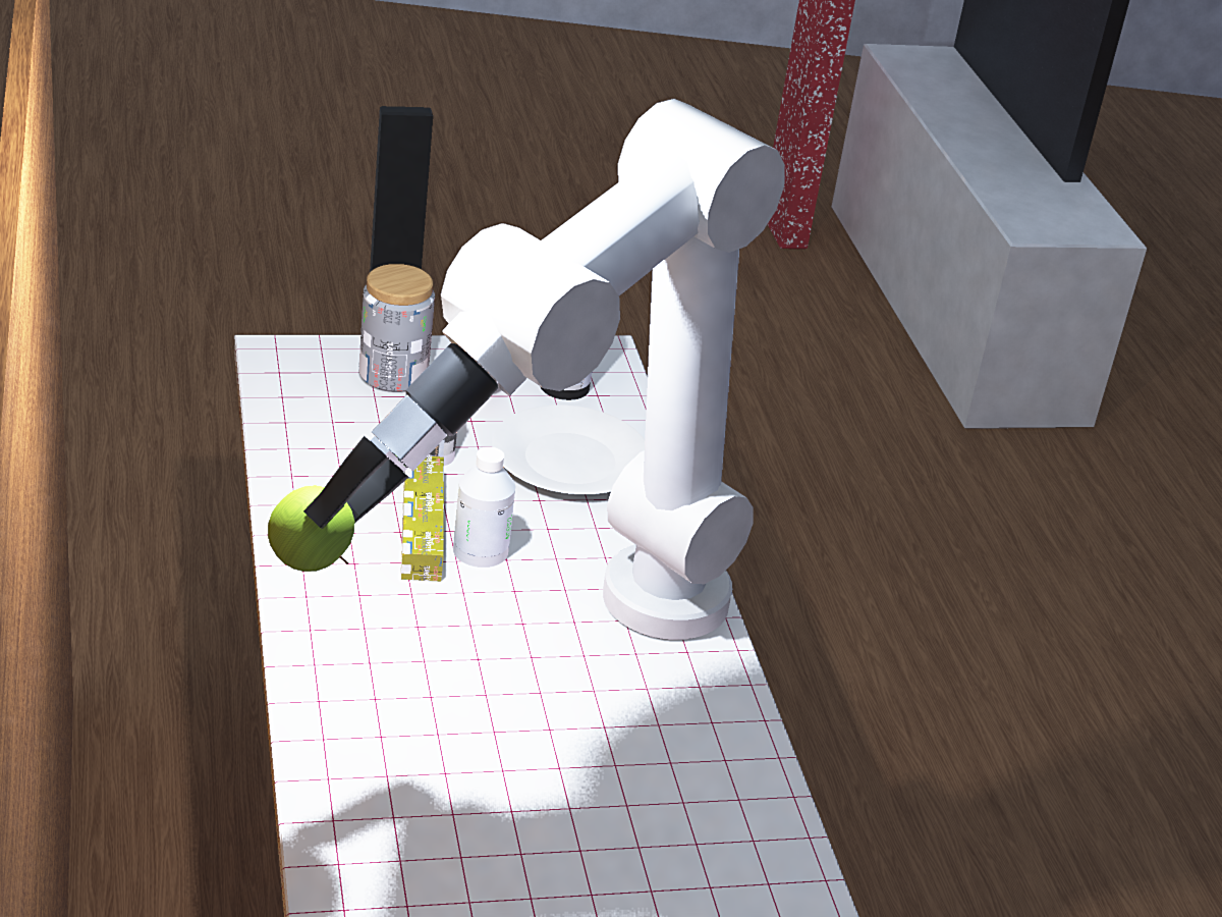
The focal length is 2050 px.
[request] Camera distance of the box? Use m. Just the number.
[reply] 2.3
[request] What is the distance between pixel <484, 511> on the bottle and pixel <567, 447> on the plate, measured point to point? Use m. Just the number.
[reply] 0.28
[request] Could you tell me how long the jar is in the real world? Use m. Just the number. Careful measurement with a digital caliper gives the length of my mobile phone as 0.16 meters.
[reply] 0.16
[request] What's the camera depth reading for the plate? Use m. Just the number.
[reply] 2.52
